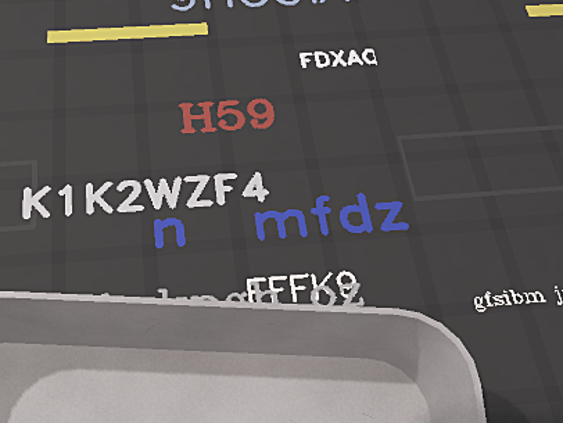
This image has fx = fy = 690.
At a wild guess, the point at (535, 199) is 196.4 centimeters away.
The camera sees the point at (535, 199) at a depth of 30.3 centimeters.
